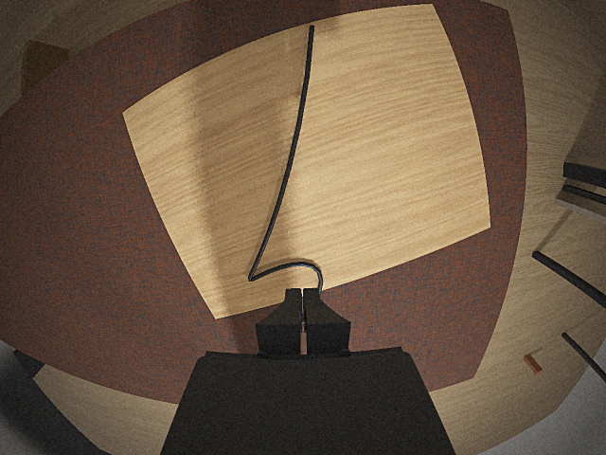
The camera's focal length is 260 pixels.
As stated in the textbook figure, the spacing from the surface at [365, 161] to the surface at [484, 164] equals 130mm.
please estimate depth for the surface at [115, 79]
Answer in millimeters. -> 182
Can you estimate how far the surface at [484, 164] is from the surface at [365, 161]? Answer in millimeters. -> 130
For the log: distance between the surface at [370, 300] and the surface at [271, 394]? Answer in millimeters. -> 212
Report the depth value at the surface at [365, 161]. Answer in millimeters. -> 213
